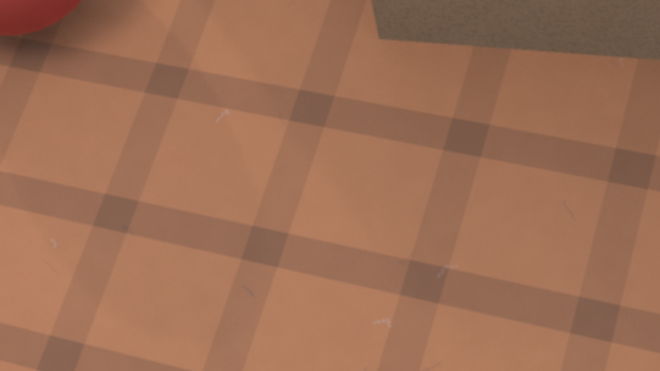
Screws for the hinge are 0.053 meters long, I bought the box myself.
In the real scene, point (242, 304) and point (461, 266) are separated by 0.079 meters, point to point.
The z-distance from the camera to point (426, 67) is 0.658 meters.
